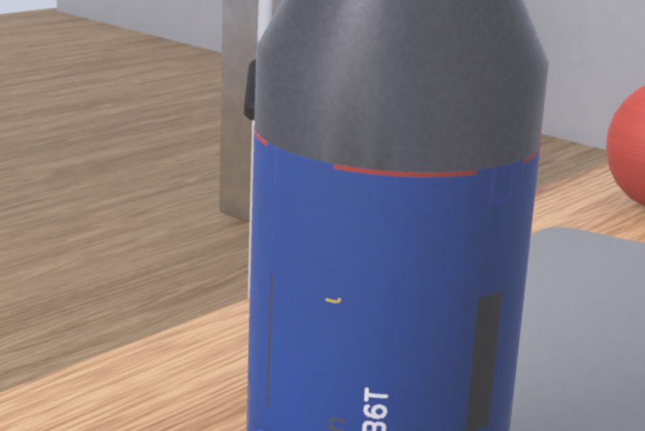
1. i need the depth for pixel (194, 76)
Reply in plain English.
Close to 4346 millimetres.
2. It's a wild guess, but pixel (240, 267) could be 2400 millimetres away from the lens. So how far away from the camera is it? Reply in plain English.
2621 millimetres from the camera.
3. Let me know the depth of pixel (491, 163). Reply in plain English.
It's 231 millimetres away.
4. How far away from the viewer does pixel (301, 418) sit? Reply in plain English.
Roughly 250 millimetres from the viewpoint.
